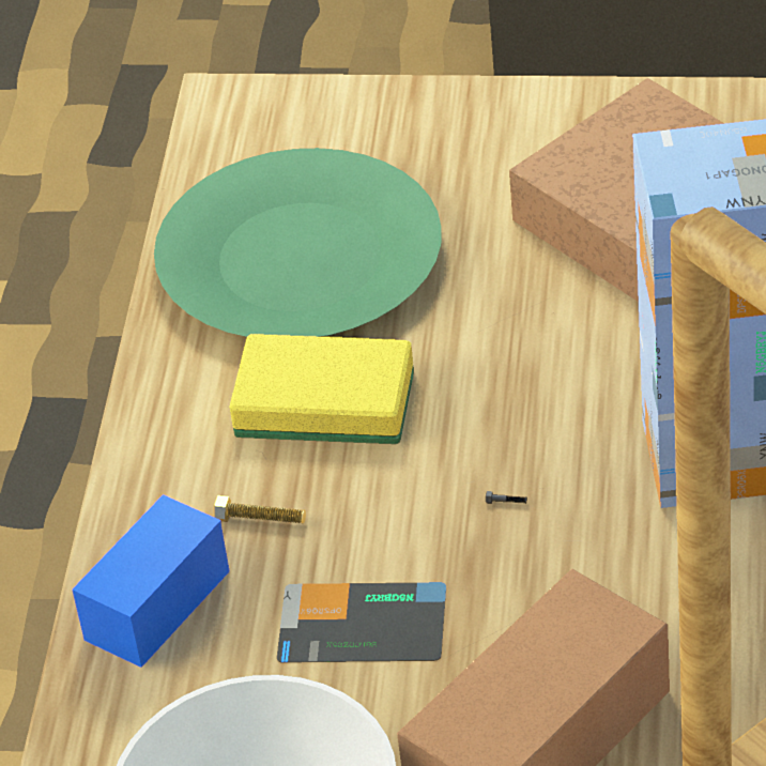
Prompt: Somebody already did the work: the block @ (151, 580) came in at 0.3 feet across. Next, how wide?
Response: 0.3 feet

